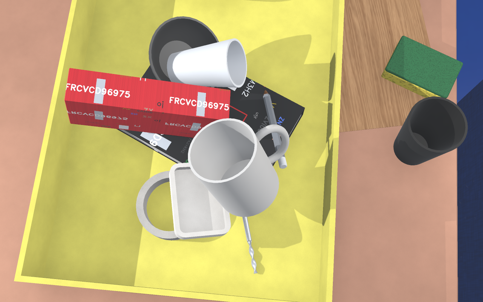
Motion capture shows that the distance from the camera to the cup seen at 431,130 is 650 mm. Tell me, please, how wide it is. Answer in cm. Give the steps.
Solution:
Depth = 65.0 cm, as given
Opposite edges: (416, 102), (438, 155)
Size in pixels = √((438 − 416)² + (155 − 102)²) = 57 px
Focal length ≈ 510 px
Physical size = depth × size in pixels ÷ focal length = 65.0 × 57 ÷ 510 = 7.3 cm
